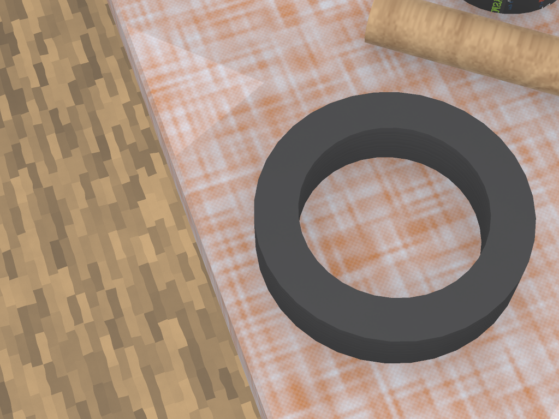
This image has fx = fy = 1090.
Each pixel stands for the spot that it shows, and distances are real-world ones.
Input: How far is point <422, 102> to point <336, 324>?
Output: Approximately 106 millimetres
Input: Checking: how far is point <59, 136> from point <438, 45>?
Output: Approximately 874 millimetres
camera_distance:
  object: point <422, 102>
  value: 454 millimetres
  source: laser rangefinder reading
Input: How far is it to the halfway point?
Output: 227 millimetres
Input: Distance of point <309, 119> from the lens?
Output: Approximately 450 millimetres
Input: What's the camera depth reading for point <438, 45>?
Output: Approximately 473 millimetres
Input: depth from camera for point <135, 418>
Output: Approximately 1124 millimetres
